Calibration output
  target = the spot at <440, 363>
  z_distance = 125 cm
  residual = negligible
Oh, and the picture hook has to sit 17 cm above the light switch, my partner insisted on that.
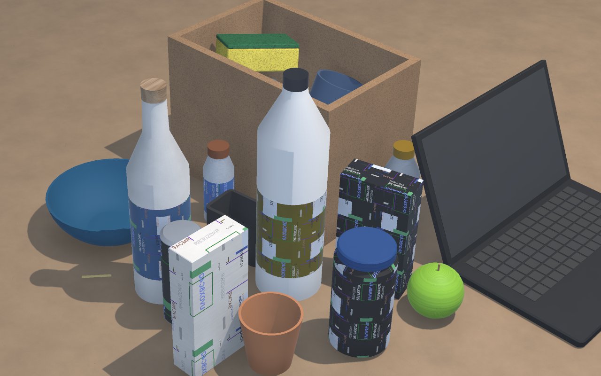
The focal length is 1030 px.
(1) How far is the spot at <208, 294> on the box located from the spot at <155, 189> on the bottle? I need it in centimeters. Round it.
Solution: As the crow flies, the spot at <208, 294> on the box to the spot at <155, 189> on the bottle is 15 cm.
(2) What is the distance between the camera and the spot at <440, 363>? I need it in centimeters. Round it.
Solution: The spot at <440, 363> has a depth from the camera of 125 cm.
